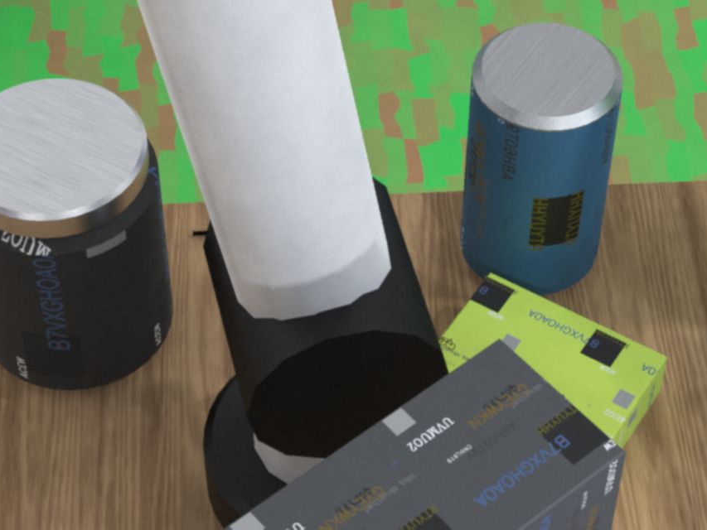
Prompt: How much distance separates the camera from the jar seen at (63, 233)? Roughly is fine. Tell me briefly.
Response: It's 33 inches away.

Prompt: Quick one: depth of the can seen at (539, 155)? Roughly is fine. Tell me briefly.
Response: 35 inches, roughly.

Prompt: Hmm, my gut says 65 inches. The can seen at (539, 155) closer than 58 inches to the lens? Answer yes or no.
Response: yes

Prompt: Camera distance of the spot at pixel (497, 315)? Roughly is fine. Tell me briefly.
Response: Roughly 36 inches.

